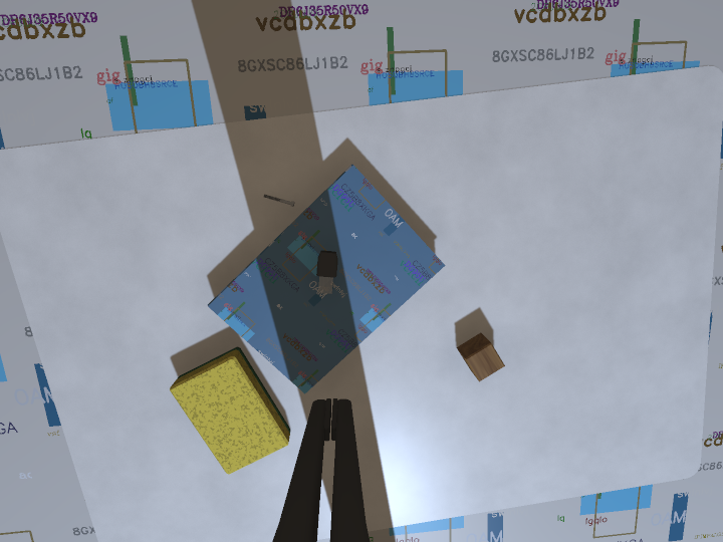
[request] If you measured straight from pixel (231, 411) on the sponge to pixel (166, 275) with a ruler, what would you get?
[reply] around 13.7 centimetres
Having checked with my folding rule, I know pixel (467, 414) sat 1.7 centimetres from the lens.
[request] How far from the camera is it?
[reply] I think there's been a mix-up: it looks like 42.4 centimetres, not 1.7 centimetres.
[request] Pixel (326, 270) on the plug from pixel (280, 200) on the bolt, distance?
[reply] around 7.6 centimetres
